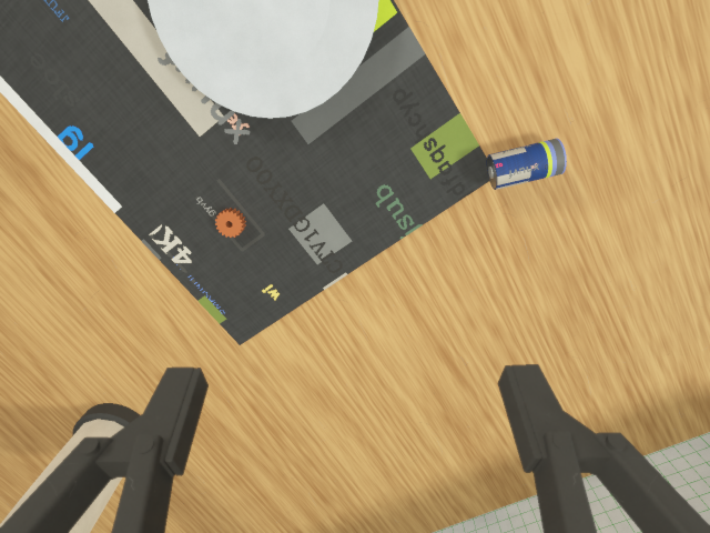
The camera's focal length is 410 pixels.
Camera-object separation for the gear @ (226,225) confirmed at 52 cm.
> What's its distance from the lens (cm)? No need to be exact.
52
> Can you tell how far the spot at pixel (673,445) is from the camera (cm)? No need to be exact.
65
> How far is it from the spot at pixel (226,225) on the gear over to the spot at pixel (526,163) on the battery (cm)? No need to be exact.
36
